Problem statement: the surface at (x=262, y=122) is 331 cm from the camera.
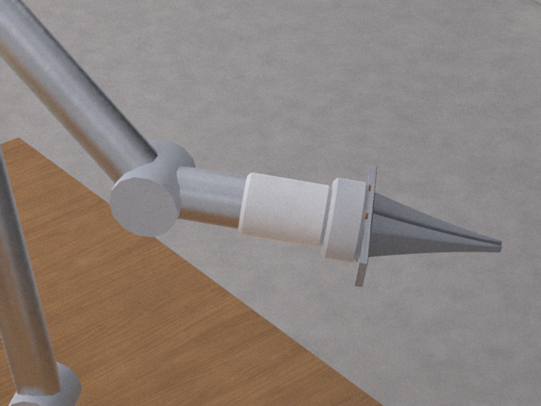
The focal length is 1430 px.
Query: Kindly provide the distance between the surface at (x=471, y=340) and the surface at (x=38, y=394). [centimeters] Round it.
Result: 149
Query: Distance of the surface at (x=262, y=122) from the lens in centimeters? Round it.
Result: 331
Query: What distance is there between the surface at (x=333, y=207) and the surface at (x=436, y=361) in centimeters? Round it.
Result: 156
